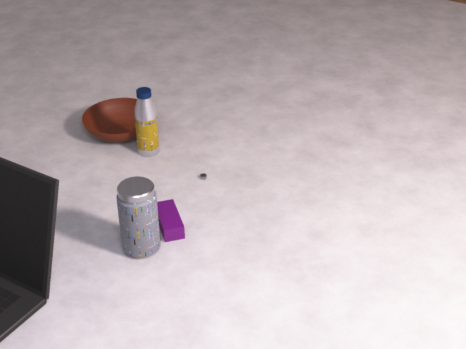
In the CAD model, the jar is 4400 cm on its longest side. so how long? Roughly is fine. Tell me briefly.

Roughly 14 cm. The 4400 cm figure must have the wrong number or unit.

